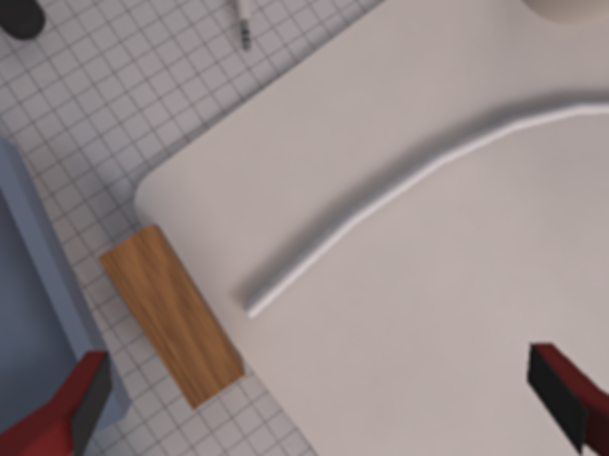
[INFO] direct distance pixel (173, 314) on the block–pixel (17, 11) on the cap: 14 centimeters.
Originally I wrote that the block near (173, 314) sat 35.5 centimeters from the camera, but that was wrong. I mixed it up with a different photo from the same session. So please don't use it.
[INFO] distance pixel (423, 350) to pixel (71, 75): 19.9 centimeters.
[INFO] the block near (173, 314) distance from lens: 22.7 centimeters.
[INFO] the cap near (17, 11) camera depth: 23.5 centimeters.
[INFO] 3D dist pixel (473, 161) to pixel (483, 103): 2.8 centimeters.
